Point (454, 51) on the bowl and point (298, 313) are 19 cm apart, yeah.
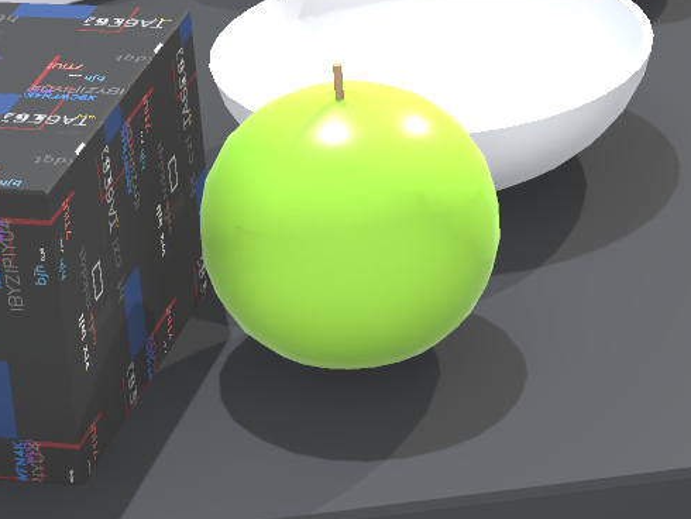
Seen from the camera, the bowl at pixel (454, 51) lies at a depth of 88 cm.
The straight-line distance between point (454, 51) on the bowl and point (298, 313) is 19 cm.
